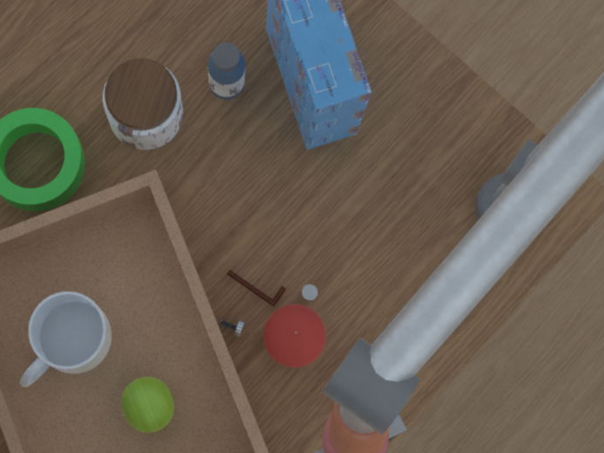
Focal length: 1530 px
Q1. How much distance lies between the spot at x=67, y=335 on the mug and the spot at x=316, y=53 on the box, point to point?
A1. around 1.4 feet

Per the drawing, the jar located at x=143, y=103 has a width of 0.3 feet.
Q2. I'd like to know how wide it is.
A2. 0.3 feet

